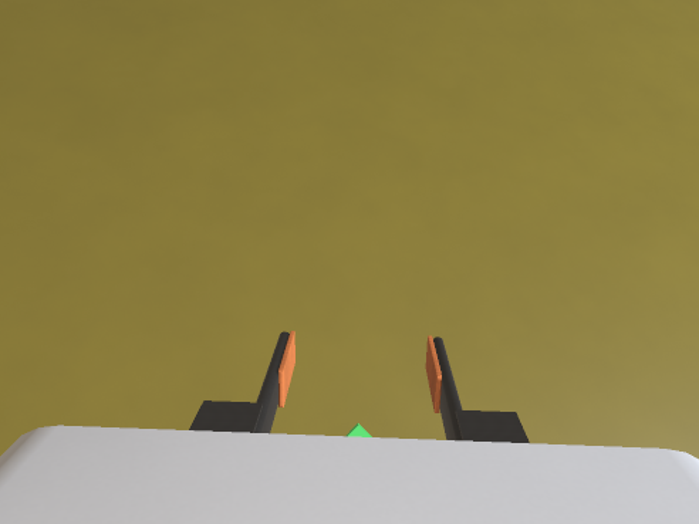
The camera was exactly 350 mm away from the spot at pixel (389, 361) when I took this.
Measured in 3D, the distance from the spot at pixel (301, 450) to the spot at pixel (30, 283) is 323 mm.
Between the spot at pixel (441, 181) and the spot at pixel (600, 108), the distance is 190 mm.
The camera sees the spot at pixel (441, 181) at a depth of 441 mm.
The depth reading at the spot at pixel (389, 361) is 350 mm.
